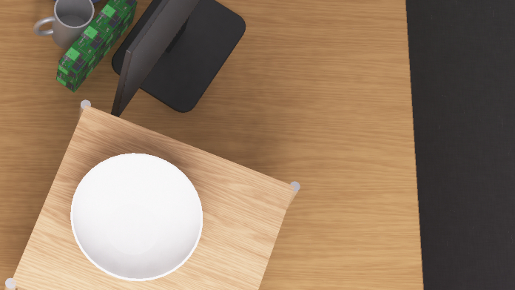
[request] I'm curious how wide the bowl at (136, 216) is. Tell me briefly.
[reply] roughly 0.19 metres
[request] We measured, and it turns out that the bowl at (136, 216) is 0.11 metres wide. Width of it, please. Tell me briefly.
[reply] Based on your figure, 0.11 metres.
